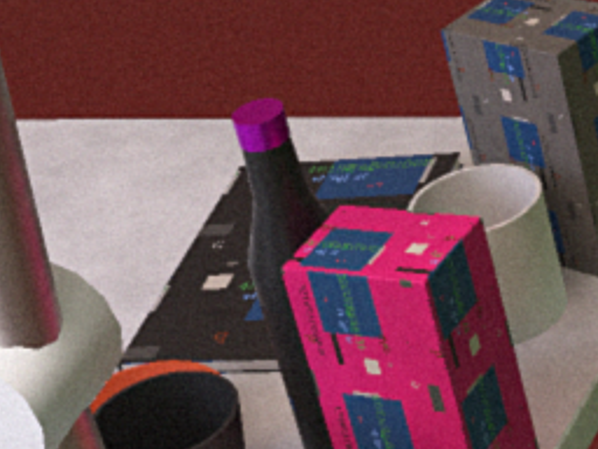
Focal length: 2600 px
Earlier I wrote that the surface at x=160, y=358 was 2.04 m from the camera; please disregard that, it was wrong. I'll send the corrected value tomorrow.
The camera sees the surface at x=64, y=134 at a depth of 2.03 m.
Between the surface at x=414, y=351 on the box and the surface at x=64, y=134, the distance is 0.69 m.
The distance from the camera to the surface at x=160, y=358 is 1.69 m.
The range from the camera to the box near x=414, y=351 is 1.41 m.
